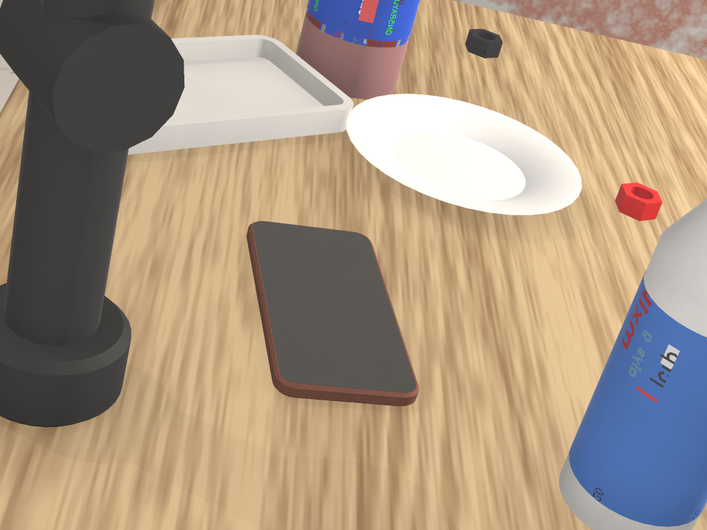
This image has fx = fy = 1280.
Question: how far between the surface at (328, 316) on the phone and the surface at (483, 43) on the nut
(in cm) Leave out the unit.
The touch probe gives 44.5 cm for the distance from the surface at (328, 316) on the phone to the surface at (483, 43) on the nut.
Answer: 44.5

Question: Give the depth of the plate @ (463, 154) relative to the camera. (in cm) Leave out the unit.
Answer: 85.5

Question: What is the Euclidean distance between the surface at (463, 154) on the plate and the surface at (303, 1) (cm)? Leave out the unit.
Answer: 25.7

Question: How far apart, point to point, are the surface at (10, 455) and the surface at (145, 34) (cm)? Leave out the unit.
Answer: 18.3

